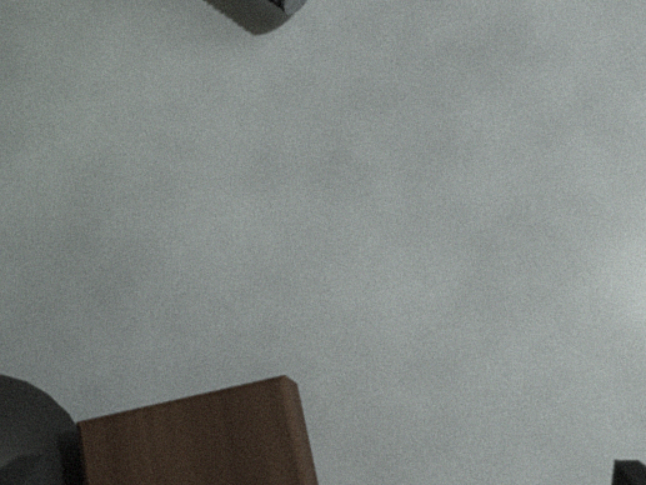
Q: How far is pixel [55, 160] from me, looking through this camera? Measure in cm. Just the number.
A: 21.8
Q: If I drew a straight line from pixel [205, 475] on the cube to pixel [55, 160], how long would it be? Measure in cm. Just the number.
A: 11.8
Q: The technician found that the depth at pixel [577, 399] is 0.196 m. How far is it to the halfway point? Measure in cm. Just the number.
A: 9.8
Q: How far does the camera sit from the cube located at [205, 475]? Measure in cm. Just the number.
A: 14.8
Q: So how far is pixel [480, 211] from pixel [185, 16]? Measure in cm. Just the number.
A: 11.4
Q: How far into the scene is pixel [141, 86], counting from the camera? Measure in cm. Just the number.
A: 22.3
